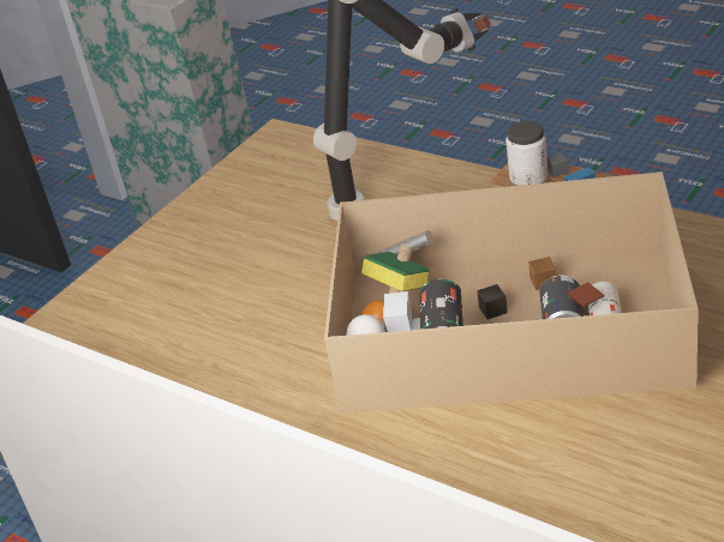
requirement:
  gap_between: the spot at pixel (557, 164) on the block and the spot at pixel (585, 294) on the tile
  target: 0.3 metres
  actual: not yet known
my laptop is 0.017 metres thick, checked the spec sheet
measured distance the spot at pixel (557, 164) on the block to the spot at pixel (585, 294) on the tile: 0.4 metres.
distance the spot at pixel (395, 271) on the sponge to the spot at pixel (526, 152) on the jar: 0.4 metres.
